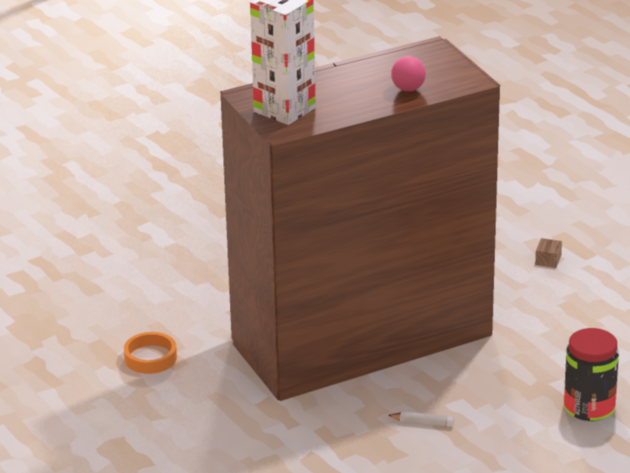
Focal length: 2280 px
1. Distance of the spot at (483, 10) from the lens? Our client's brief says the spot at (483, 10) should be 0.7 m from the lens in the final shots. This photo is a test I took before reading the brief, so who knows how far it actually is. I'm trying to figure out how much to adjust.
5.05 m
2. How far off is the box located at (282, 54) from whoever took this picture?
3.57 m
